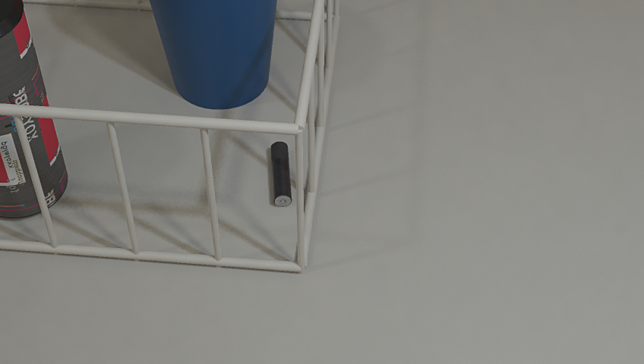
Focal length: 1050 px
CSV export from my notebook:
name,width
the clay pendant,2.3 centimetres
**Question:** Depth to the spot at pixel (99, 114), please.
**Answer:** Relative to the camera, the spot at pixel (99, 114) sits at a depth of 49.8 centimetres.

